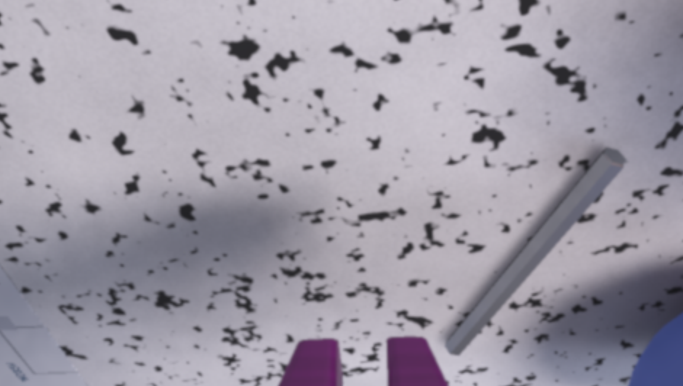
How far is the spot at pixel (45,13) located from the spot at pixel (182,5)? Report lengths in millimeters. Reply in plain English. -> Taking depth into account, the spot at pixel (45,13) and the spot at pixel (182,5) are 23mm apart.
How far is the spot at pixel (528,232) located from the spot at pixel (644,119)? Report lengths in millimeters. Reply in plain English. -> The distance from the spot at pixel (528,232) to the spot at pixel (644,119) is 38mm.
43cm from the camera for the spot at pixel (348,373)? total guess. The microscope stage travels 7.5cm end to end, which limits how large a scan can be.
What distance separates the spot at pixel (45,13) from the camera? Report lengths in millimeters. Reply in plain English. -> Seen from the camera, the spot at pixel (45,13) lies at a depth of 122mm.
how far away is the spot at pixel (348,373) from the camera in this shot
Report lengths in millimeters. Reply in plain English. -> The camera sees the spot at pixel (348,373) at a depth of 210mm.
